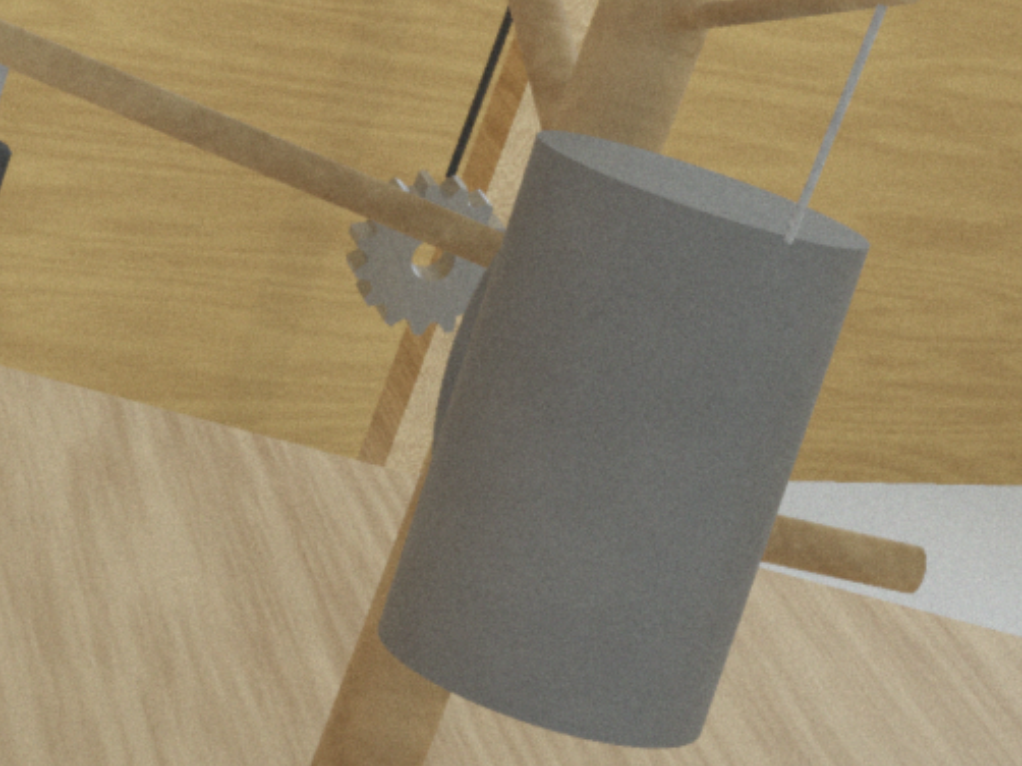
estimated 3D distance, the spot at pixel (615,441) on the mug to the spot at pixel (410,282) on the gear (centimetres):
18.6
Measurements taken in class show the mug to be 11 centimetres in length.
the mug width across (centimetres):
6.8
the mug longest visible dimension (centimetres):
11
